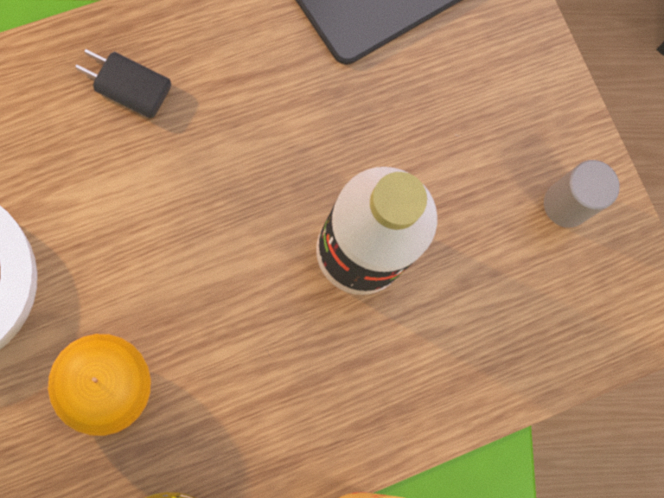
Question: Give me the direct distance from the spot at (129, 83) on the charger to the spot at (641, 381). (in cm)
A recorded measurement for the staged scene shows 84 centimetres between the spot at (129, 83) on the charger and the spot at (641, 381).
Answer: 84 centimetres.

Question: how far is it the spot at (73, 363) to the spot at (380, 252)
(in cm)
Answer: Approximately 17 centimetres.

